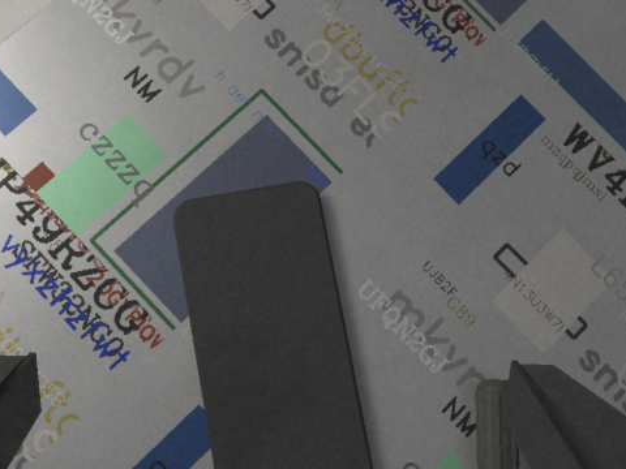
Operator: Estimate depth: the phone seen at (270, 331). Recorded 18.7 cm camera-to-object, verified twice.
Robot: The camera is 18.7 cm from the phone seen at (270, 331).
